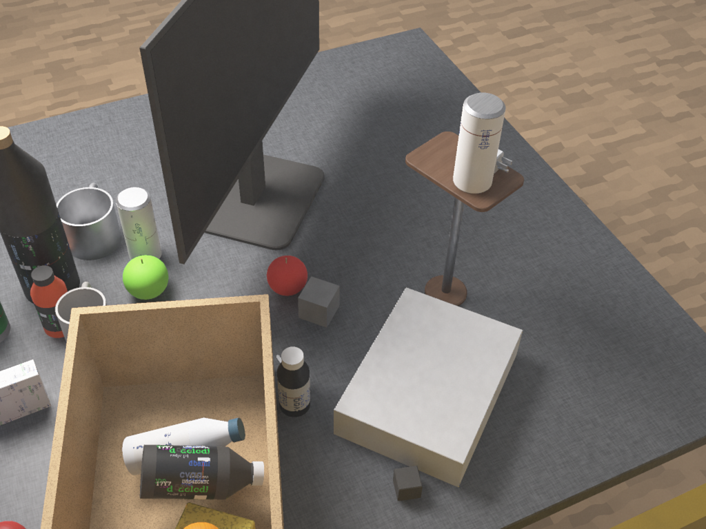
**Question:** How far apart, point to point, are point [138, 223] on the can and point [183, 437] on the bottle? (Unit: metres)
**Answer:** 0.393 m

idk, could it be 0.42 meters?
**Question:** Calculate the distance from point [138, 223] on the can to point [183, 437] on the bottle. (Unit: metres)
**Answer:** 0.393 m

